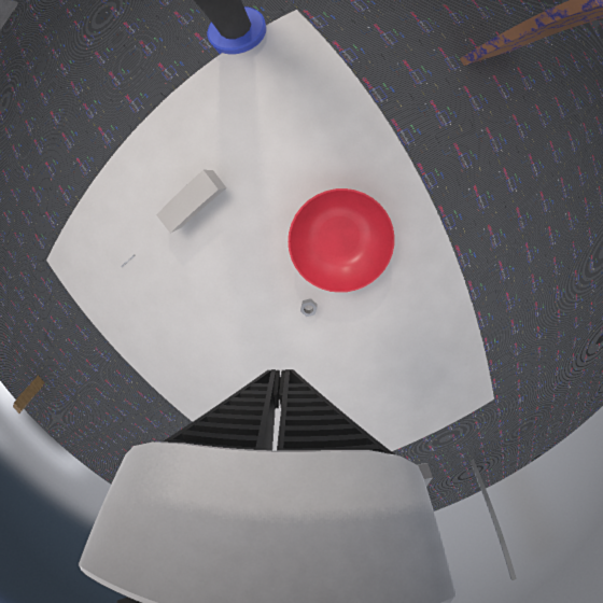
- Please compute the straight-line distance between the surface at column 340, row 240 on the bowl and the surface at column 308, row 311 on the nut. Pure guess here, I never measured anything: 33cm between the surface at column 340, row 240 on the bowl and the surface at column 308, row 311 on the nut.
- 13.5cm
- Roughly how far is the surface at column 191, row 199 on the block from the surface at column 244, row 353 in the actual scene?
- 30.7cm
